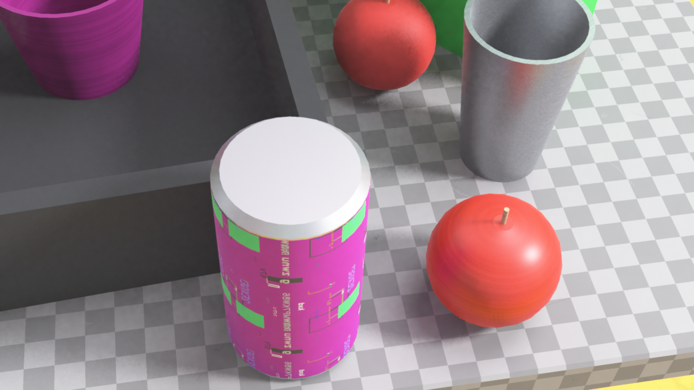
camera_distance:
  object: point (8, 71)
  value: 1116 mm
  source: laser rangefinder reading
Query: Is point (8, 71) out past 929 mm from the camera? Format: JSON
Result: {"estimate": true}
